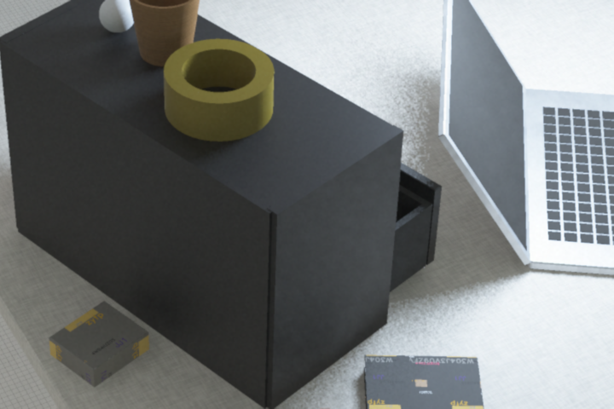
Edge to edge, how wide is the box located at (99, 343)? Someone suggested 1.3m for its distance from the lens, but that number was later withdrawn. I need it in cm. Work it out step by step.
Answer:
Depth ≈ 191.7 cm
Edges: (66, 366), (131, 320)
Apparent span = √((131 − 66)² + (366 − 320)²) = 80 px
Focal length ≈ 1750 px
Real span = depth × apparent span / focal length = 191.7 × 80 / 1750 = 8.8 cm
